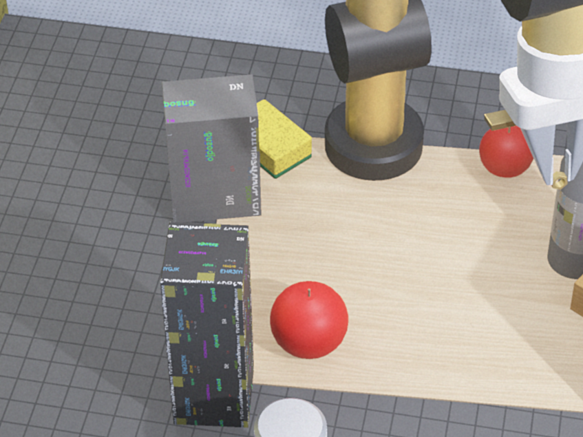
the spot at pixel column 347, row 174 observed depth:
1.96 m.
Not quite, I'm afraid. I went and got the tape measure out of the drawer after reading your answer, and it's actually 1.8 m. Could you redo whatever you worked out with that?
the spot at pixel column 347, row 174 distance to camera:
1.8 m.
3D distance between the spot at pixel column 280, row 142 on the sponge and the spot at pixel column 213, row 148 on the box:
0.13 m.
